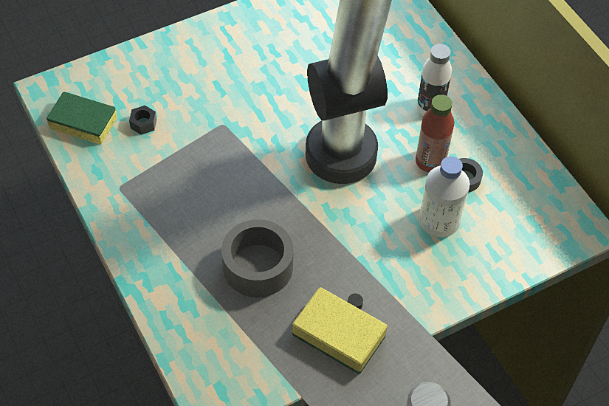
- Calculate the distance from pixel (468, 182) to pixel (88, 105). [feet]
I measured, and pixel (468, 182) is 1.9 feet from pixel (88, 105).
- I get 1.9 feet.
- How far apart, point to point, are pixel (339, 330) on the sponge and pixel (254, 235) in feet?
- 0.6 feet
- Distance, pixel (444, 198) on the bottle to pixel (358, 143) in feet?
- Straight line: 0.5 feet.
